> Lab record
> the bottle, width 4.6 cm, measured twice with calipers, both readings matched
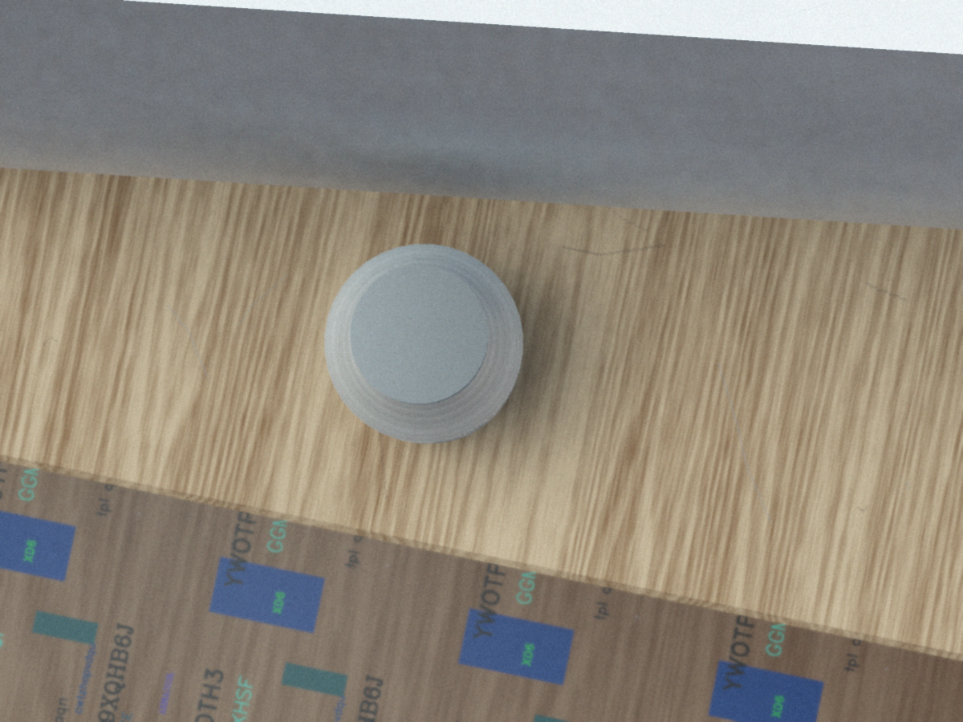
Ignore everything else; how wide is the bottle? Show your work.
Real span ~ 4.6 cm (given)
No estimate is needed, so the answer is 4.6 cm.
